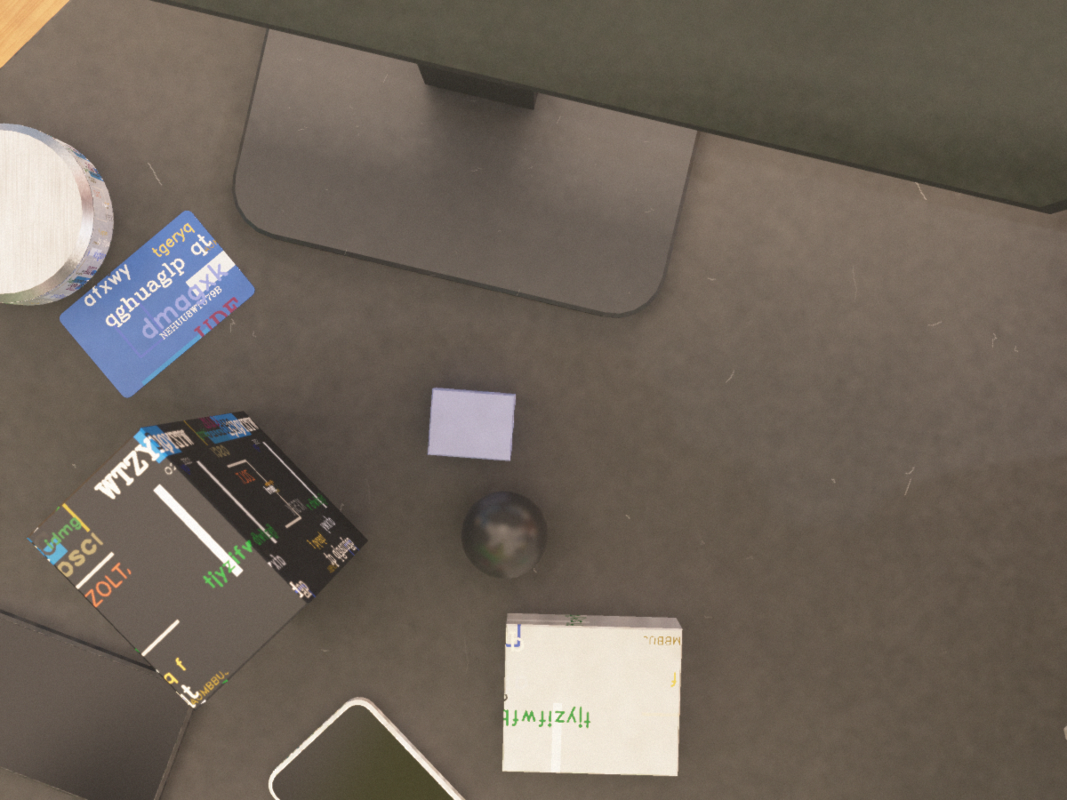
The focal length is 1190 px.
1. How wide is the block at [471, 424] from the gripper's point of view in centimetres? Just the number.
4
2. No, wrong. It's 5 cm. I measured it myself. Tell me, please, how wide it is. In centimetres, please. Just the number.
5
